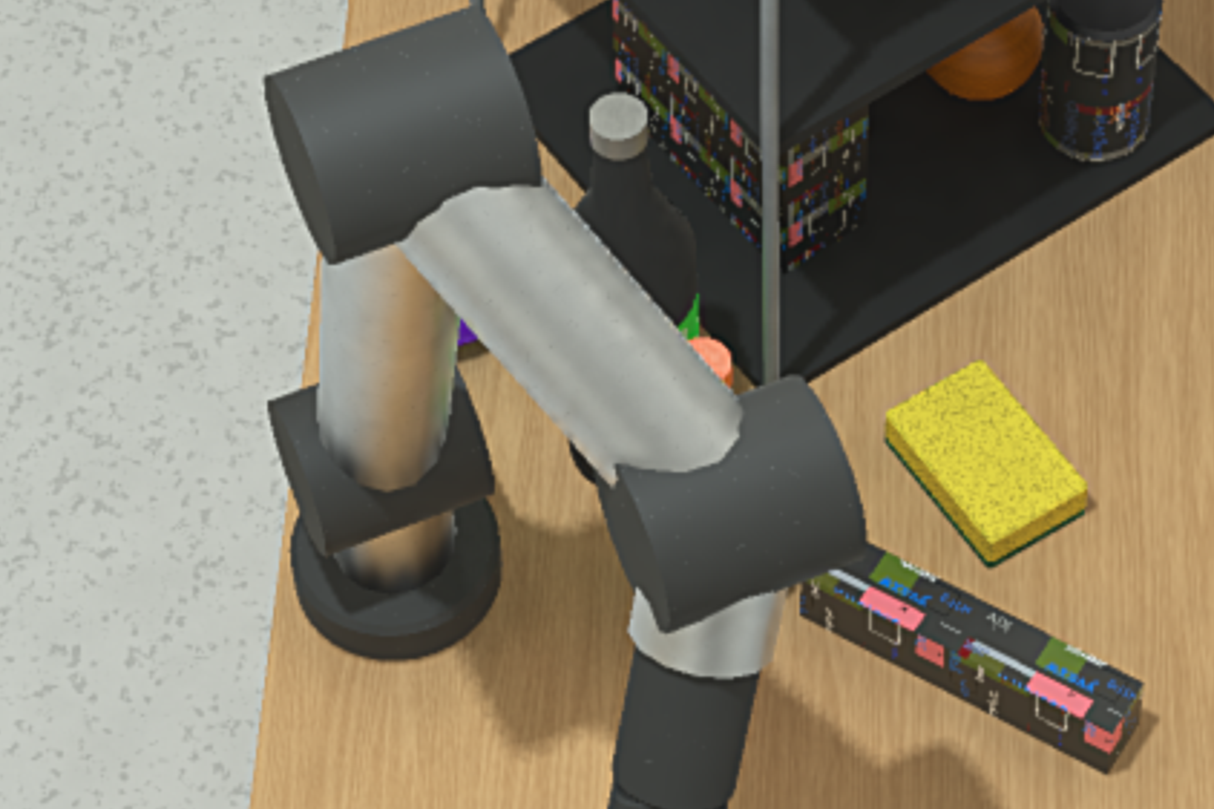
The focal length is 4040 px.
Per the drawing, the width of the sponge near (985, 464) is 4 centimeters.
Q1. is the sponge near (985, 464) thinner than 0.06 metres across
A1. yes

